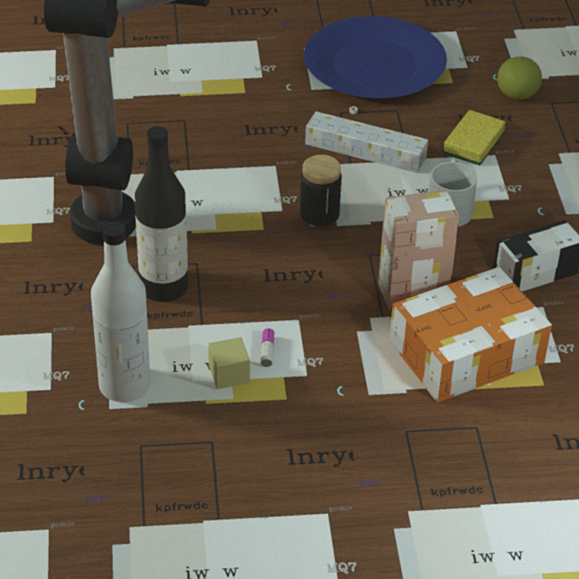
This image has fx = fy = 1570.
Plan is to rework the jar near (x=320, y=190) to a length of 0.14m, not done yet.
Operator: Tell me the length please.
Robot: around 0.12m
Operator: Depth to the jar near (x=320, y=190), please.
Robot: around 2.51m
